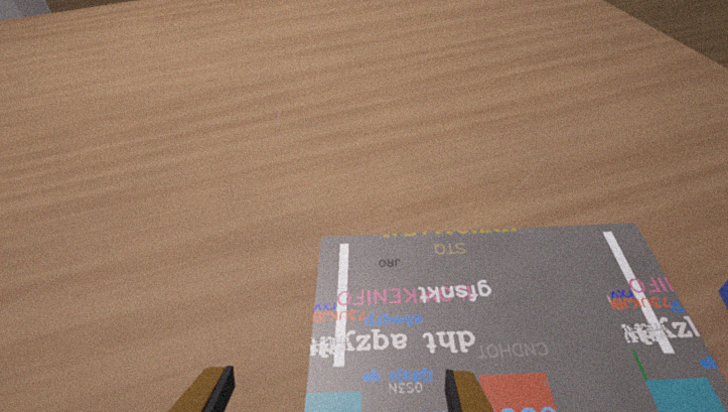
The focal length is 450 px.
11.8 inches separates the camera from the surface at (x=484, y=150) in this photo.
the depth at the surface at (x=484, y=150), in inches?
11.8
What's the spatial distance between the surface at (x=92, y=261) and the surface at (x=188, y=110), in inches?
5.9
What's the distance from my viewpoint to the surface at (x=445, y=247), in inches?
9
